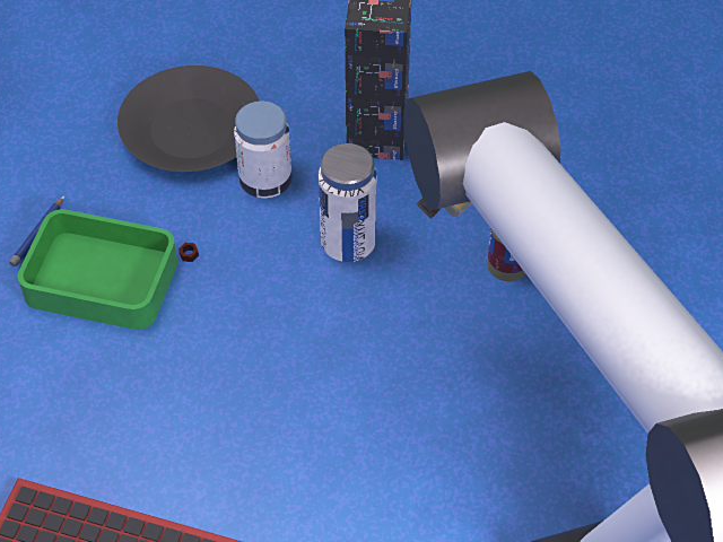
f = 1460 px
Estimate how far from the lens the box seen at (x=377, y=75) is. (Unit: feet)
5.2ft
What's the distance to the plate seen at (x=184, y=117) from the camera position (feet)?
5.7ft
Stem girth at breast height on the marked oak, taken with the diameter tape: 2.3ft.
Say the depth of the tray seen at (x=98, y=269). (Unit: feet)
5.3ft
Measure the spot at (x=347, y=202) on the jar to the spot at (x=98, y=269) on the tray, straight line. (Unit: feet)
1ft
